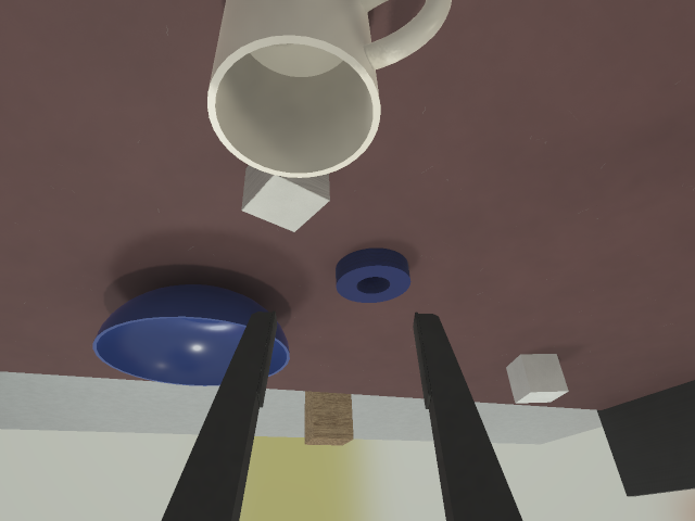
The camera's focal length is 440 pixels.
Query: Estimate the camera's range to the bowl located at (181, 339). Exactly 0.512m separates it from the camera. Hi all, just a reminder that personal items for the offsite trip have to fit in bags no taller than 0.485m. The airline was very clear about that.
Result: 0.512m
